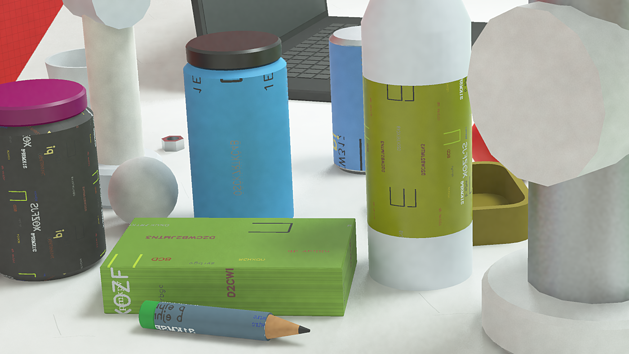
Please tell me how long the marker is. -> around 11.9 cm
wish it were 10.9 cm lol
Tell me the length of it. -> around 11.9 cm
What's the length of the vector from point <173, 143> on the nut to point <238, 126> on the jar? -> around 27.1 cm
